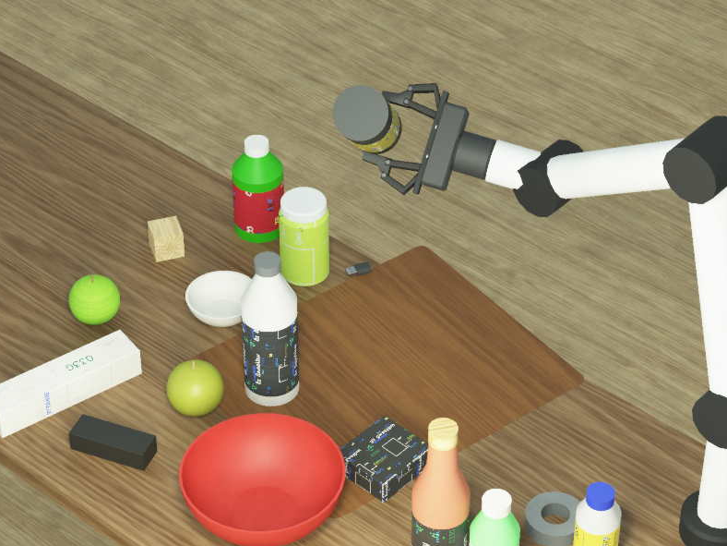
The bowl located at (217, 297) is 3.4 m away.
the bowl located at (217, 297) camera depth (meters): 3.4
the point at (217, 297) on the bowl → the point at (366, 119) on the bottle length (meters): 0.56
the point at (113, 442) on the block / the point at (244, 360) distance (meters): 0.23
